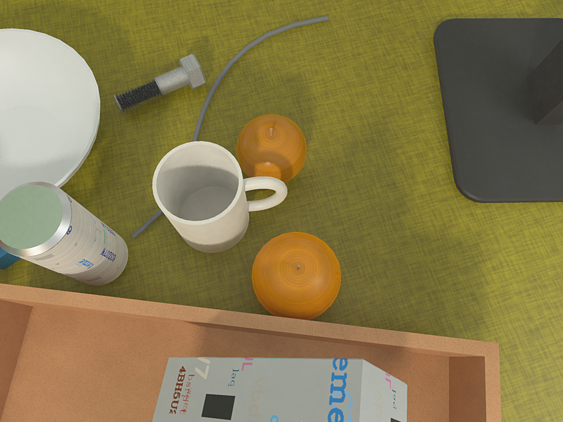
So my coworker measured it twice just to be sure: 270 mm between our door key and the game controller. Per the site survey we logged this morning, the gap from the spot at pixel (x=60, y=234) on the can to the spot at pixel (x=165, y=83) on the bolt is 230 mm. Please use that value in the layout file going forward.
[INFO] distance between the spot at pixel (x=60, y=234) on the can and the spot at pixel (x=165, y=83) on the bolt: 230 mm.
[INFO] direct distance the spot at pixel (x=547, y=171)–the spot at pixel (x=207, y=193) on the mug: 357 mm.
